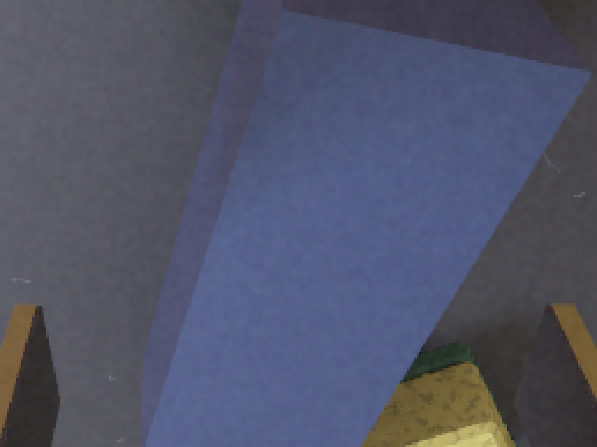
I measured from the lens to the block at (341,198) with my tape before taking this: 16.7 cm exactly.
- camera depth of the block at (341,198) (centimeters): 16.7
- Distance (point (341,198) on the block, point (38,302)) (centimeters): 11.3
